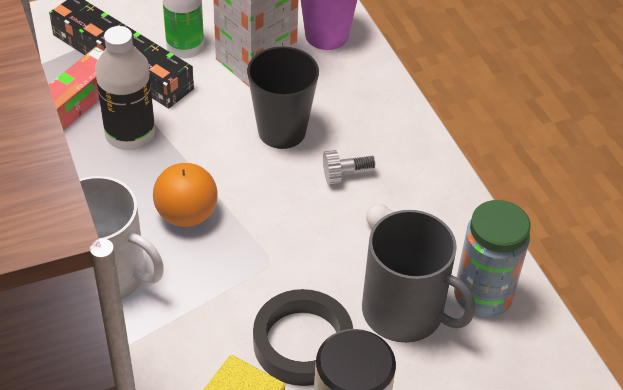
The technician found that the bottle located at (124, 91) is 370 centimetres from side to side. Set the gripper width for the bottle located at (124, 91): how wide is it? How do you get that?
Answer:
370 centimetres can't be right, so I'll go by the picture.
Distance from the camera ≈ 131.9 cm
Endpoints: (98, 91), (150, 84)
Size in the image = √((150 - 98)² + (91 - 84)²) = 52 px
Focal length ≈ 1160 px
Physical size = distance from the camera · size in the image / focal length = 131.9 · 52 / 1160 = 5.9 cm
